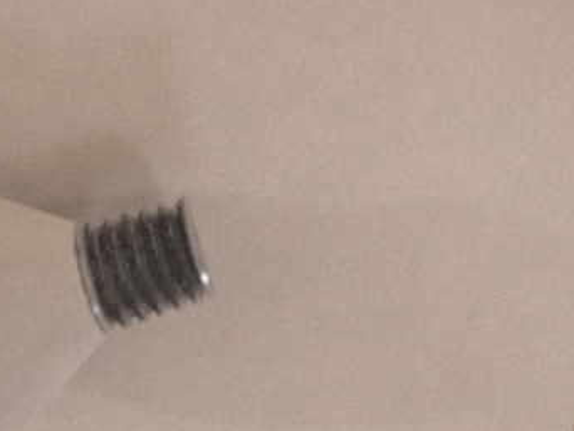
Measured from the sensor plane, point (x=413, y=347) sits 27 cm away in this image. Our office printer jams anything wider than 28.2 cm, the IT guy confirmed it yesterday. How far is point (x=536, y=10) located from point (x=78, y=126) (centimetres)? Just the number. 12.2
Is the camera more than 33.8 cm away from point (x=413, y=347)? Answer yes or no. no
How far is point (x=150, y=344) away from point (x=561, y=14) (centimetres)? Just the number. 14
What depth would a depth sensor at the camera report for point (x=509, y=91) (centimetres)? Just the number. 25.4
